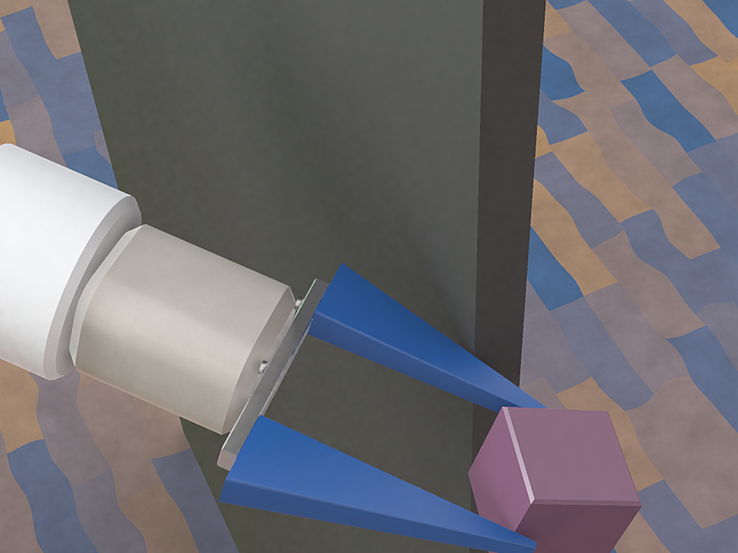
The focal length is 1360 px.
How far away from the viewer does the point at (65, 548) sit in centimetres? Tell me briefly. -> It's about 170.5 centimetres away.
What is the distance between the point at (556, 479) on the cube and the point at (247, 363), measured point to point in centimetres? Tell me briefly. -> Straight line: 10.6 centimetres.
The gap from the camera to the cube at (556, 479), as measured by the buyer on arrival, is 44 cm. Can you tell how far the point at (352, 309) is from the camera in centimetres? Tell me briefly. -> The depth is 49 centimetres.
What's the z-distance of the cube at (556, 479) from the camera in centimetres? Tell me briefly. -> The camera is 44 centimetres from the cube at (556, 479).
